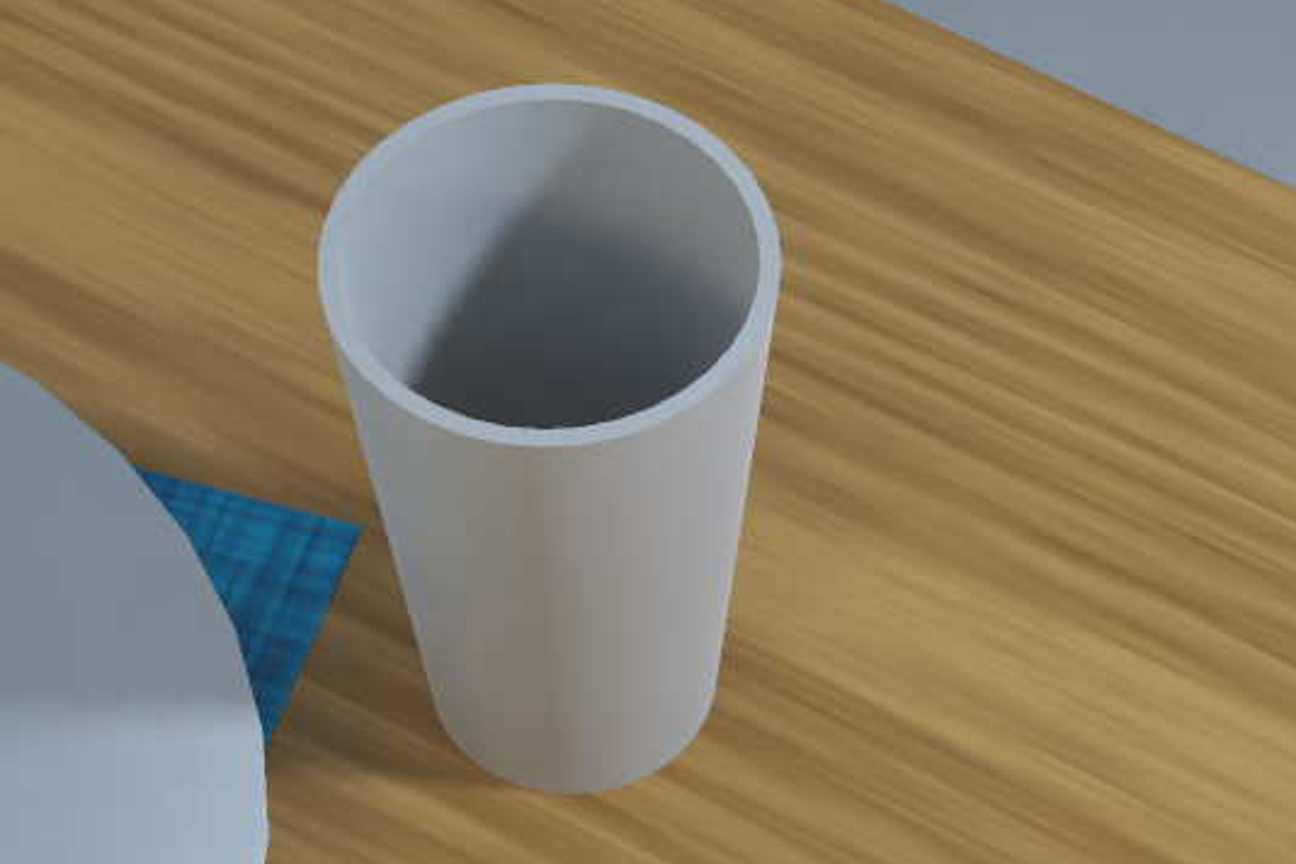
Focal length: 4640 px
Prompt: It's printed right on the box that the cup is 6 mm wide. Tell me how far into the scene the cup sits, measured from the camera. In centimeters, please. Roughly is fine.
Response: 71 centimeters

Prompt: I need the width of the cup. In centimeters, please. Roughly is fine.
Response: That 6 mm doesn't fit this picture. I'd estimate 6 centimeters.

